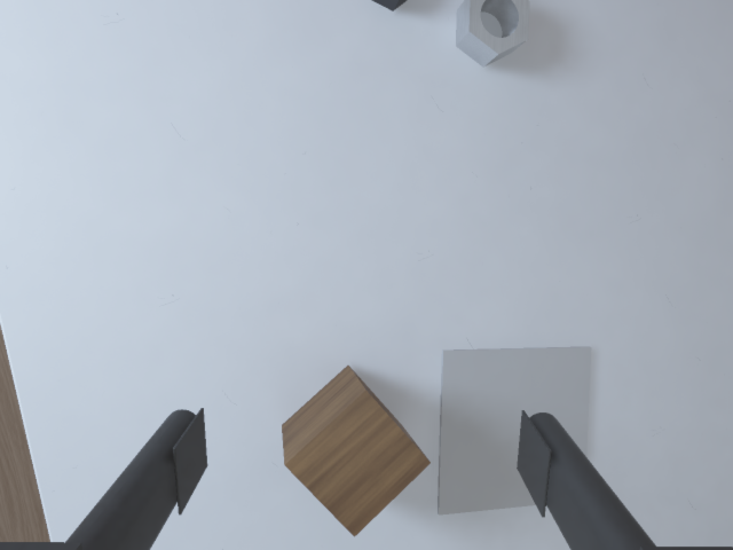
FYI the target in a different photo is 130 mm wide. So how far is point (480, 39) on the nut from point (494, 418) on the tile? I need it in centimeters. 23.8 centimeters.
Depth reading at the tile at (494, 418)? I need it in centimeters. 30.8 centimeters.
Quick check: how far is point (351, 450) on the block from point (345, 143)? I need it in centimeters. 17.5 centimeters.
